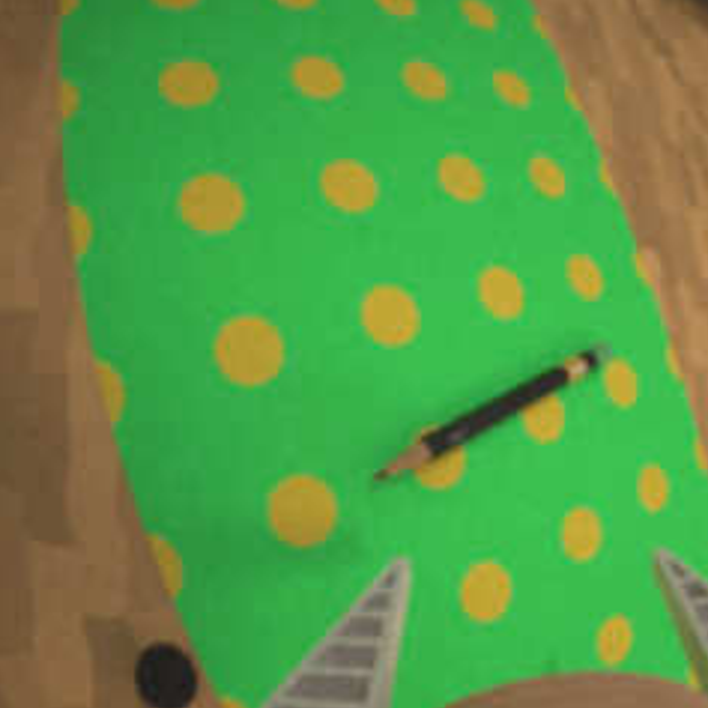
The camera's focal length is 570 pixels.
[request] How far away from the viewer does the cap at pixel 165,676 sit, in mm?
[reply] About 147 millimeters
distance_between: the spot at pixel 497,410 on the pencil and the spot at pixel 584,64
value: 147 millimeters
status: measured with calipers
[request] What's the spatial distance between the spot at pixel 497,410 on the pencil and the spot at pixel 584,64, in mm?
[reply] 147 millimeters
